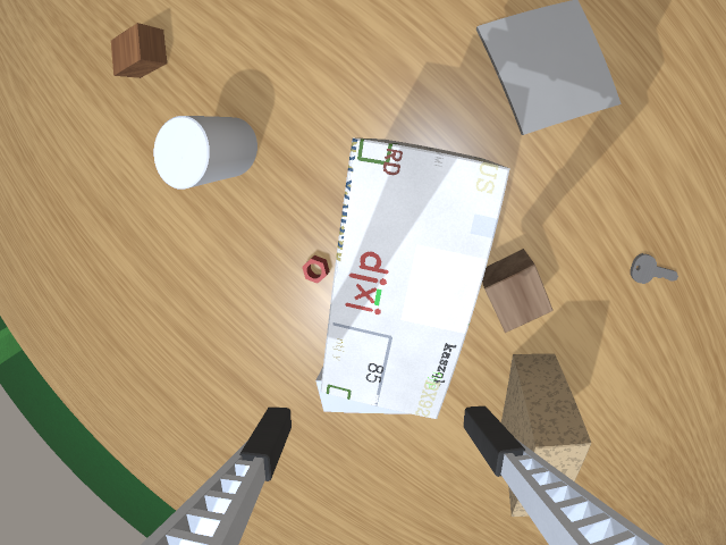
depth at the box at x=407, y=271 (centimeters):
15
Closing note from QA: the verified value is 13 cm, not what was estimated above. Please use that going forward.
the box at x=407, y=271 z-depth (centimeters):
13
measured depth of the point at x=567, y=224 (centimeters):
18
